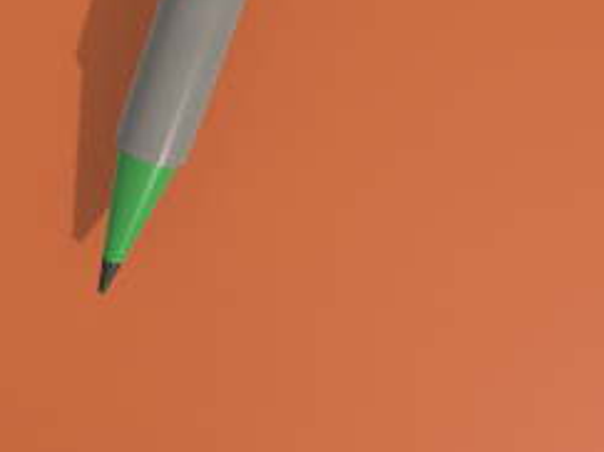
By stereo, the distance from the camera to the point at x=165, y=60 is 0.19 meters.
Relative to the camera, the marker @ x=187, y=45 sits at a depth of 0.188 meters.
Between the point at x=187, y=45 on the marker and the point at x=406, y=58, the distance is 0.047 meters.
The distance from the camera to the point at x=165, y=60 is 0.19 meters.
